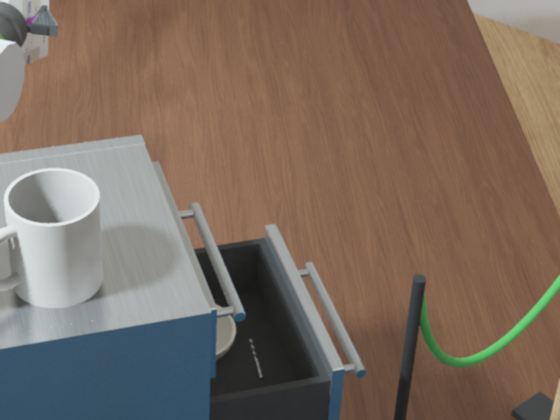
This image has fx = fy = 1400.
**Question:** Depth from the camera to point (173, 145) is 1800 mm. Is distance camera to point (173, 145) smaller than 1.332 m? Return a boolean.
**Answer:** false

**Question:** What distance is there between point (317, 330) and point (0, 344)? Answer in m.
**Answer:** about 0.264 m

